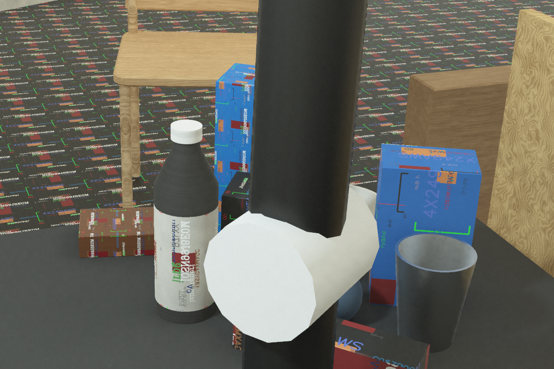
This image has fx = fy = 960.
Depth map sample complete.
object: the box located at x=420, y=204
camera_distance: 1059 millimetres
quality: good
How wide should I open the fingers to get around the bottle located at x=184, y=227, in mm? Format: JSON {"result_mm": 67}
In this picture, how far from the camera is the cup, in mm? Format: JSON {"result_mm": 990}
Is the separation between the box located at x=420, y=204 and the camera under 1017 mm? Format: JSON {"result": false}
